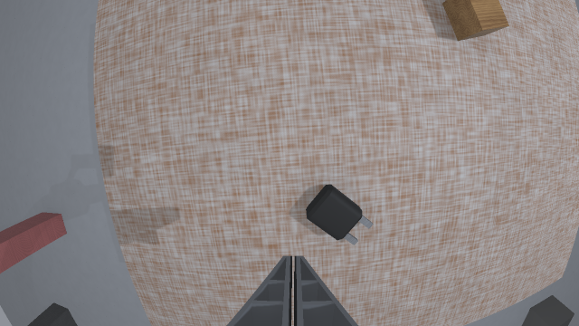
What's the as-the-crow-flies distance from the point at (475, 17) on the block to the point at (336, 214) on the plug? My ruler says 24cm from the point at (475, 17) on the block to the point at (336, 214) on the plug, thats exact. Straight line: 24cm.
